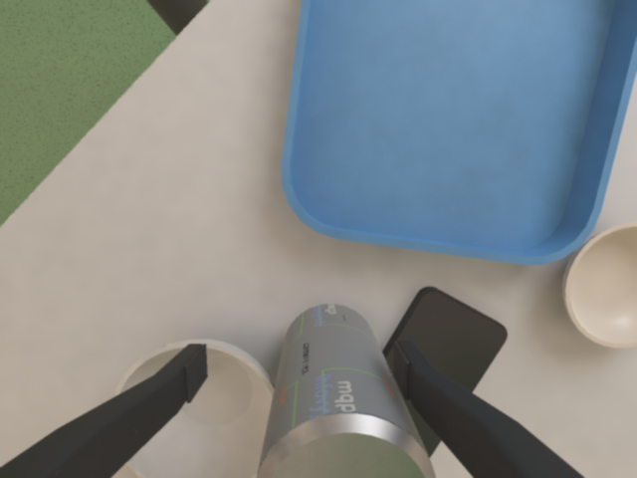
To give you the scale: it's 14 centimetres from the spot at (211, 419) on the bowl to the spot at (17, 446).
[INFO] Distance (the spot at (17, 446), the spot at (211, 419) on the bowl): 14 centimetres
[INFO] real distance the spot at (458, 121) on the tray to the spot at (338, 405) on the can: 17.7 centimetres
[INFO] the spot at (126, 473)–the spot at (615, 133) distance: 38.5 centimetres
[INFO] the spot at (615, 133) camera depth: 17.9 centimetres
